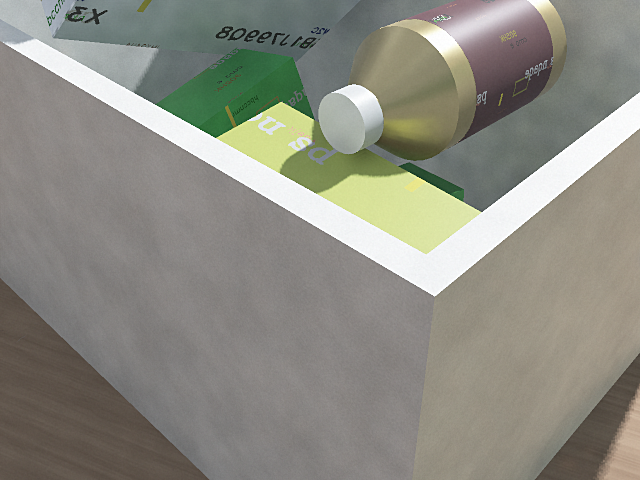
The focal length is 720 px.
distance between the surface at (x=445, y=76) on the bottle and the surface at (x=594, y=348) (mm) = 152
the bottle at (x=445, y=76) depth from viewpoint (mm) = 337
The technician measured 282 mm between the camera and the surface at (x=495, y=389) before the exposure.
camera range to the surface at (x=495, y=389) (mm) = 282
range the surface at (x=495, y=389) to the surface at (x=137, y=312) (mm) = 191
